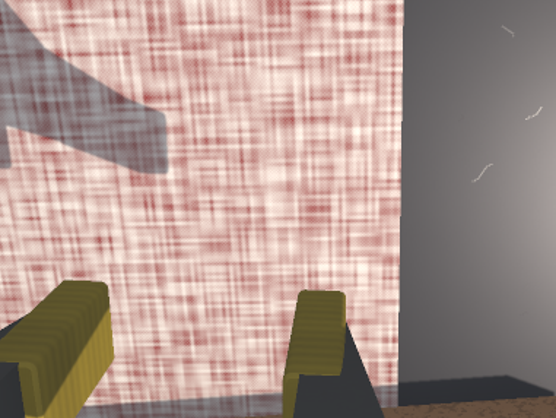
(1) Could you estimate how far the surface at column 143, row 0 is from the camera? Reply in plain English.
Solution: The surface at column 143, row 0 sits about 157 millimeters away.
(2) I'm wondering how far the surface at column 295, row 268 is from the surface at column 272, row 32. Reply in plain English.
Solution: 58 millimeters
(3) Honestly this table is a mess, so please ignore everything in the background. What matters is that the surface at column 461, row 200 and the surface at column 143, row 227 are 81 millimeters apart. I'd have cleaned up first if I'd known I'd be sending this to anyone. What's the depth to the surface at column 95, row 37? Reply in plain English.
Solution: 160 millimeters.
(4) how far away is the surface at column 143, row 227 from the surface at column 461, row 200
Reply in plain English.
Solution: 81 millimeters
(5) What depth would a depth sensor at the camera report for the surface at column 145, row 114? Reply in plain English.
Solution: That's 164 millimeters.
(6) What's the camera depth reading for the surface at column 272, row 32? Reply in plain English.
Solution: 156 millimeters.
